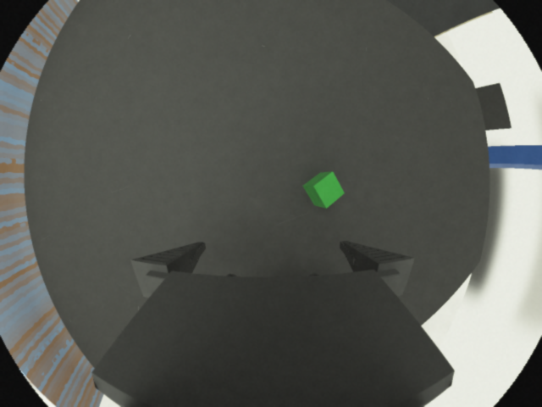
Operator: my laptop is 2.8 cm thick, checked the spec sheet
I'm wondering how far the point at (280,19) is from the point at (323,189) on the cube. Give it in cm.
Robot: 24.9
